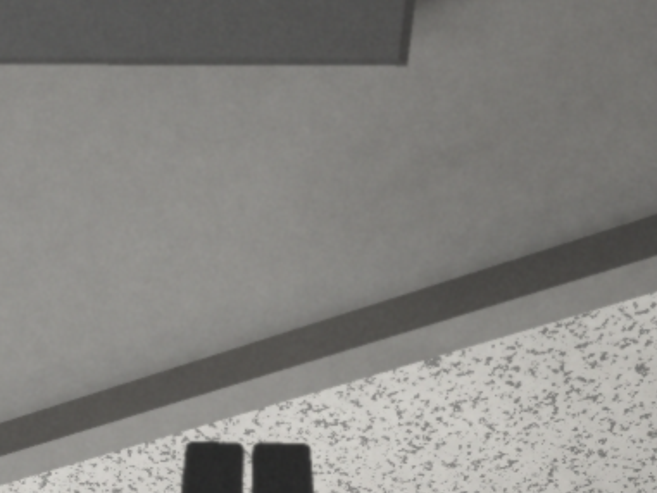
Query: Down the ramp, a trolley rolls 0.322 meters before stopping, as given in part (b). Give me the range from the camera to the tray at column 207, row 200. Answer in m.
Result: approx. 0.117 meters
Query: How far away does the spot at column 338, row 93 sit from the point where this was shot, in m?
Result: approx. 0.109 meters
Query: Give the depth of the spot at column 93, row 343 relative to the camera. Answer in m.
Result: approx. 0.13 meters
